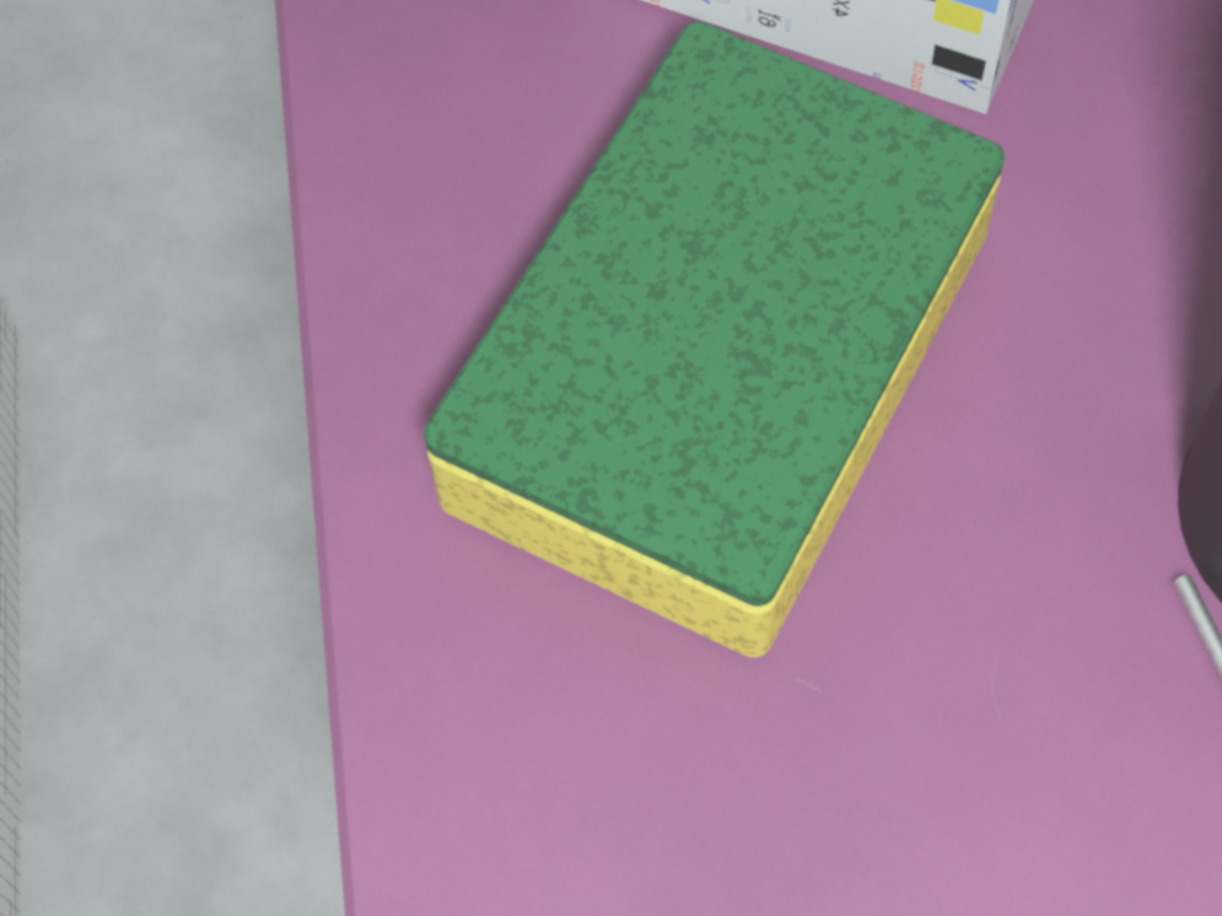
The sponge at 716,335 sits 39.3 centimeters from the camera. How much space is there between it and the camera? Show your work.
Depth: about 39.3 cm (as stated)
So the depth is 39.3 cm.
